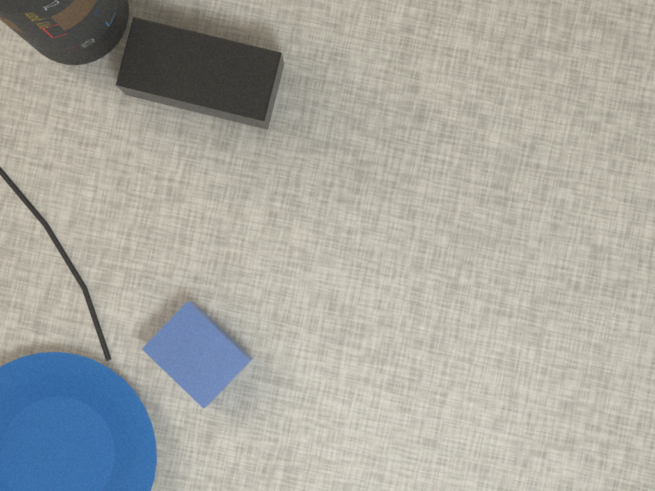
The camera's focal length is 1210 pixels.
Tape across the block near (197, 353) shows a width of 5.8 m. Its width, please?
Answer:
It looks closer to 5.8 cm, so I'd double-check that 5.8 m.
